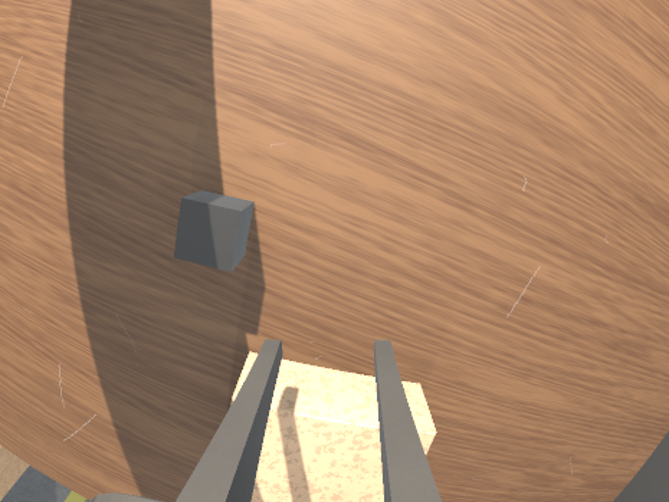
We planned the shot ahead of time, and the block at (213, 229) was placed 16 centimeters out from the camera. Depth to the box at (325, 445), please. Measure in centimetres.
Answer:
16.8
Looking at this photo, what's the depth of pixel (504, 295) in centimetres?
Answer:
19.5
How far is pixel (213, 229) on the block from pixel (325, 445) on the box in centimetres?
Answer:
10.6
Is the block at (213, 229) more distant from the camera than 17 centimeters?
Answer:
nope
